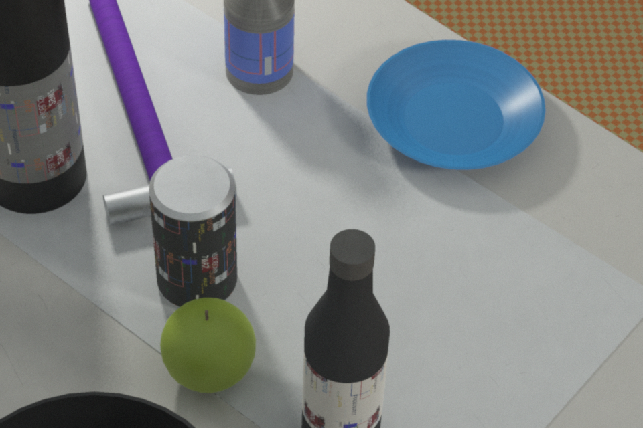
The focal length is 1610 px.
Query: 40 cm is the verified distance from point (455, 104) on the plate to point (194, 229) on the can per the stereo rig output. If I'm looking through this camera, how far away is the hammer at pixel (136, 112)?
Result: 167.3 cm.
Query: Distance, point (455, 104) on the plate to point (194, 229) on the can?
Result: 40 cm.
